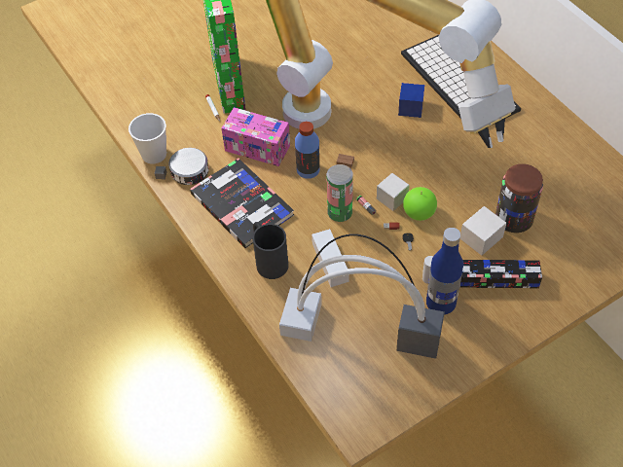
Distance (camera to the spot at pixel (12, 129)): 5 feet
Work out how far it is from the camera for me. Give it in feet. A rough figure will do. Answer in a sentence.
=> The depth is 5 feet.
